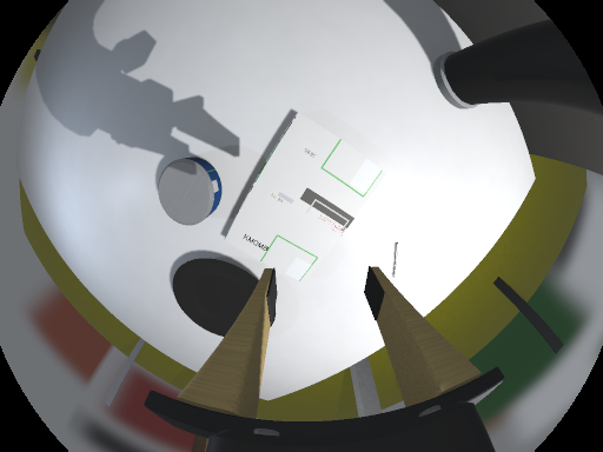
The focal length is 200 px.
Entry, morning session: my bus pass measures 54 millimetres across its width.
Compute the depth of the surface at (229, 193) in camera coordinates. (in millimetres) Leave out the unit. 249
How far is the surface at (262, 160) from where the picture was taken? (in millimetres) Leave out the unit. 234
